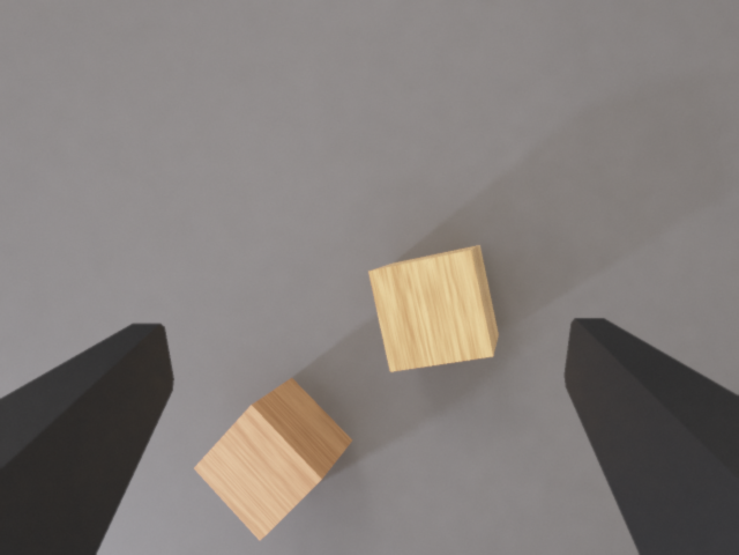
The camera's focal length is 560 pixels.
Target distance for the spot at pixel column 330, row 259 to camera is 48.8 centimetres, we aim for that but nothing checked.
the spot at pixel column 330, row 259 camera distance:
24.2 centimetres
